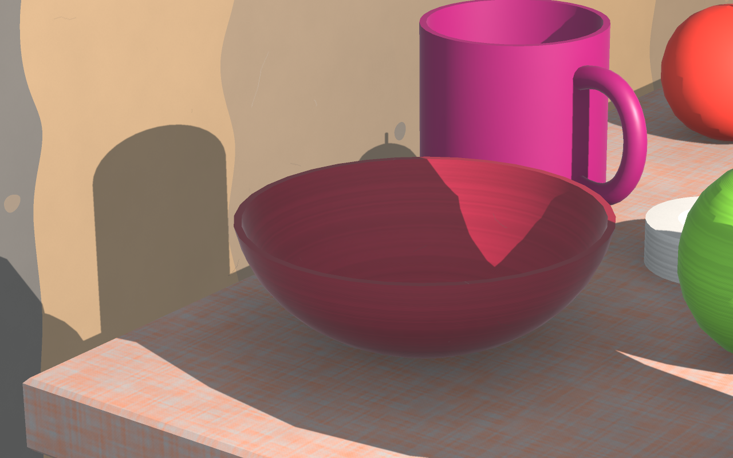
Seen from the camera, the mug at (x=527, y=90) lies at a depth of 0.905 m.
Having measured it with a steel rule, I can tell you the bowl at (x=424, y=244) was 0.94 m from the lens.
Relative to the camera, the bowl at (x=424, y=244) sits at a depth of 0.94 m.
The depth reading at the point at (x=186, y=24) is 1.26 m.
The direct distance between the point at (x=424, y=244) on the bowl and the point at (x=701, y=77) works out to 0.222 m.
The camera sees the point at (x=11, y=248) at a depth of 1.181 m.
